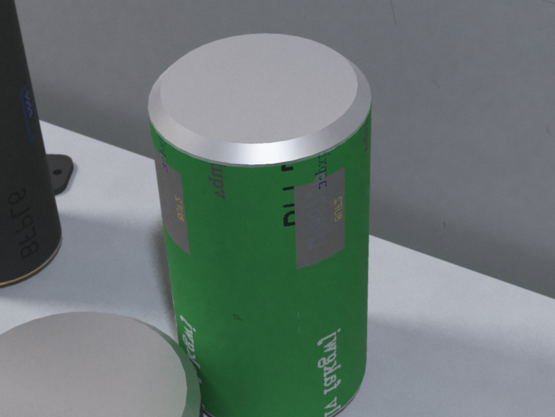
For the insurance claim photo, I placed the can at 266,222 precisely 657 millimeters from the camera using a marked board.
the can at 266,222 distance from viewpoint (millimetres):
657
